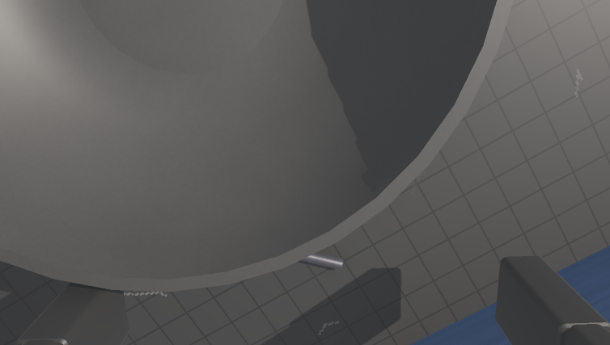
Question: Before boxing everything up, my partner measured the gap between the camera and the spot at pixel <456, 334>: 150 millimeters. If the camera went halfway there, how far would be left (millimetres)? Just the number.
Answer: 75

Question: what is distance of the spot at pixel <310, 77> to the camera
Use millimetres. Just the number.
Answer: 125

